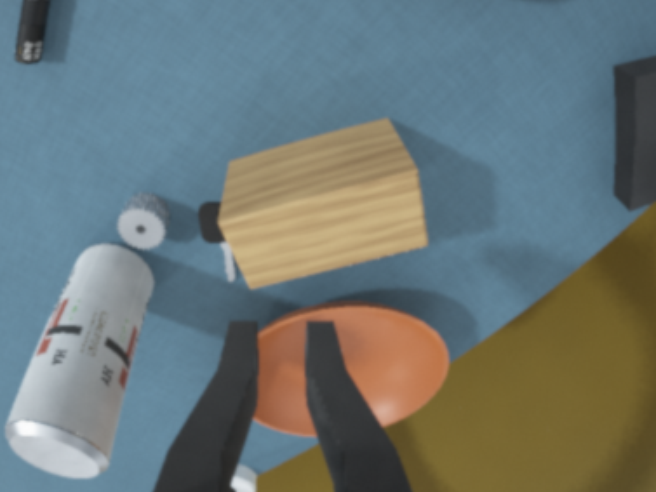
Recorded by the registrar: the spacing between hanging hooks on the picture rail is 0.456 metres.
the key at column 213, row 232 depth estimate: 0.251 metres
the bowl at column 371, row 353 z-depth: 0.332 metres
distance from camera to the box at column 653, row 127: 0.209 metres
